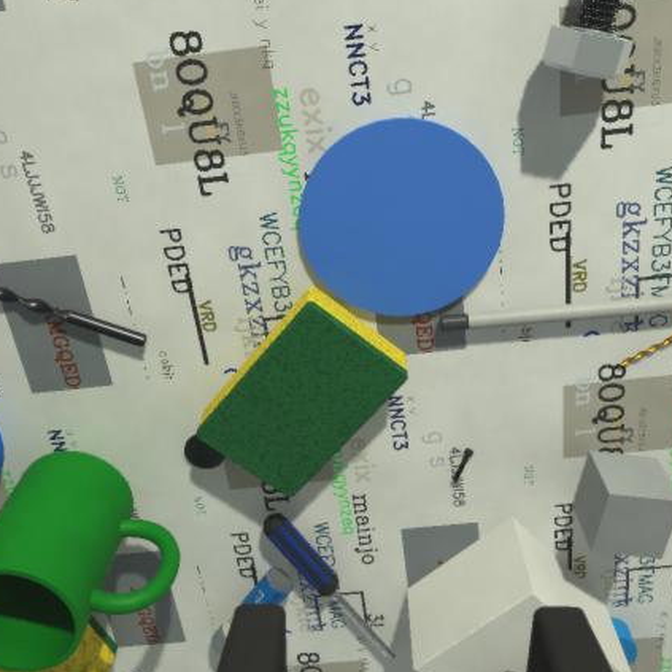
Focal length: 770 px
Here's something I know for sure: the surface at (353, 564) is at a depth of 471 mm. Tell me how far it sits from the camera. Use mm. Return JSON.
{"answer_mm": 471}
